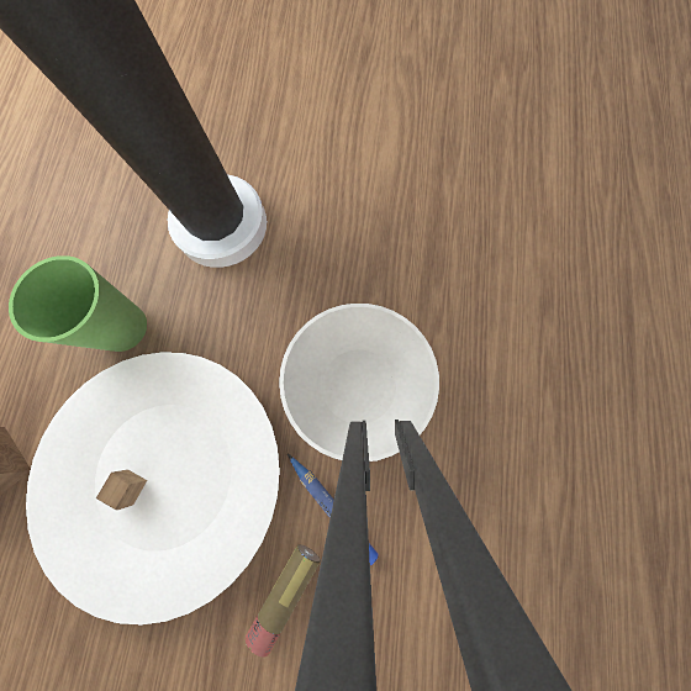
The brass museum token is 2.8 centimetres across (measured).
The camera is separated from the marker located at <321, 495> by 27.7 centimetres.
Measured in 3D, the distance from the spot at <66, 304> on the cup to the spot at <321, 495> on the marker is 26.1 centimetres.
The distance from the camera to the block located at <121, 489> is 26.9 centimetres.
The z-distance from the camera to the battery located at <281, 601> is 25.2 centimetres.
